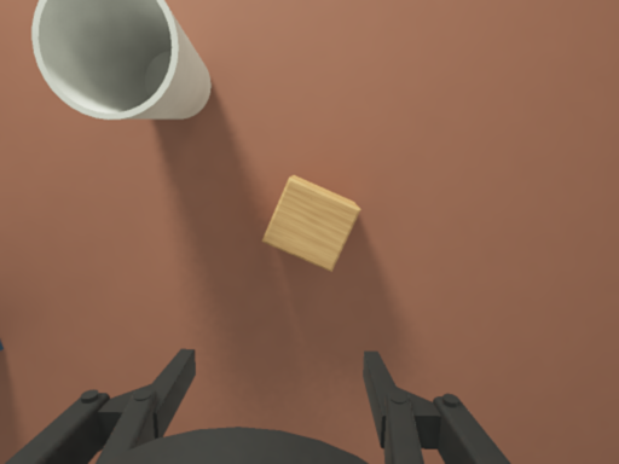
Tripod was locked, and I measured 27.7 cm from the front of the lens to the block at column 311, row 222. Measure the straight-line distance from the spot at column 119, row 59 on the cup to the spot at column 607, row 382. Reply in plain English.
The Euclidean distance from the spot at column 119, row 59 on the cup to the spot at column 607, row 382 measures 49.8 cm.
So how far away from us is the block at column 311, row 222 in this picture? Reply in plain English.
The distance between the lens and the block at column 311, row 222 is 27.7 cm.
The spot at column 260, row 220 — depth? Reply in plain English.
Along the camera's viewing axis, the spot at column 260, row 220 is 33.7 cm out.
